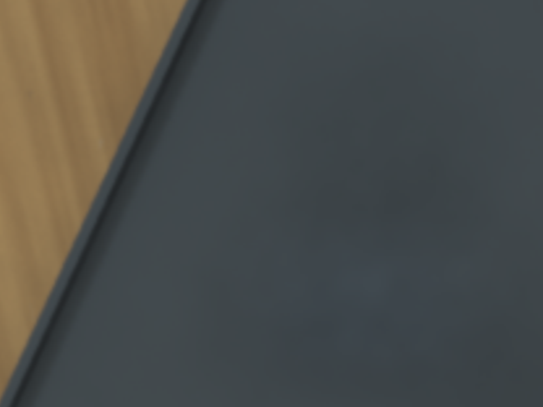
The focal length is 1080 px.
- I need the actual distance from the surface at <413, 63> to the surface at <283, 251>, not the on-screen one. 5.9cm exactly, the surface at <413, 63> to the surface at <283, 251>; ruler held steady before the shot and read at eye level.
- 5.9cm.
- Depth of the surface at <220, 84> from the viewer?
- 28.1cm.
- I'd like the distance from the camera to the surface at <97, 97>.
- 28.9cm.
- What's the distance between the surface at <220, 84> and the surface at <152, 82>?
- 1.8cm.
